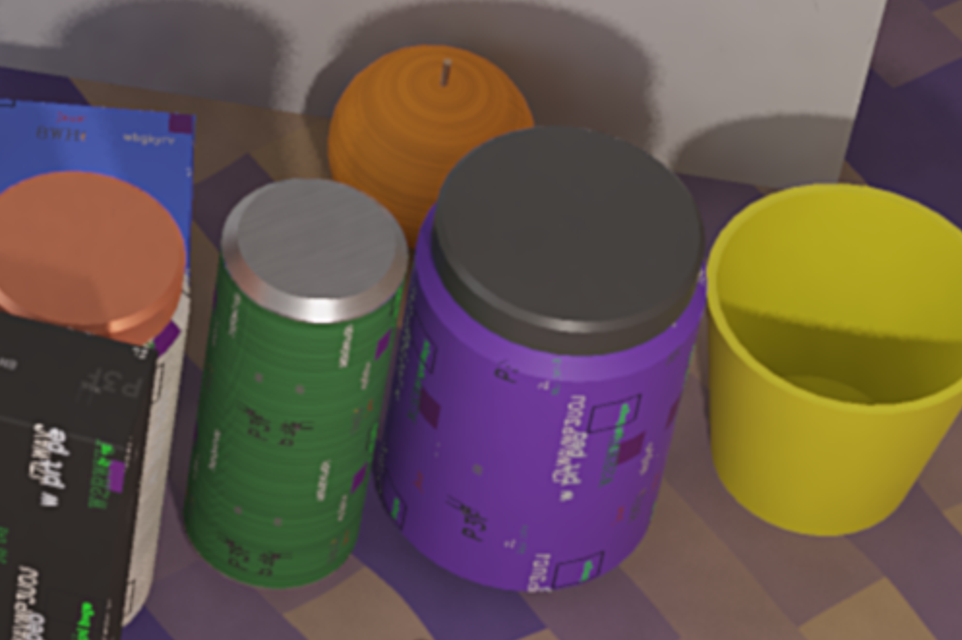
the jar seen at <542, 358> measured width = 0.3 feet
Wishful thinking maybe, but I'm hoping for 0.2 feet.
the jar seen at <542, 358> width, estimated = 0.3 feet
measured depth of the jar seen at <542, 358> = 5.2 feet
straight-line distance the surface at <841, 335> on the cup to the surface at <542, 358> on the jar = 0.5 feet
